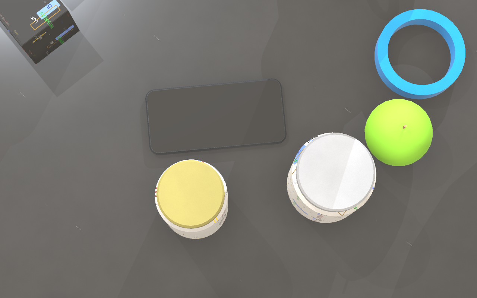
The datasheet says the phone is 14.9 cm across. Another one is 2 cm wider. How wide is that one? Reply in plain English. It works out to 16.9 cm.
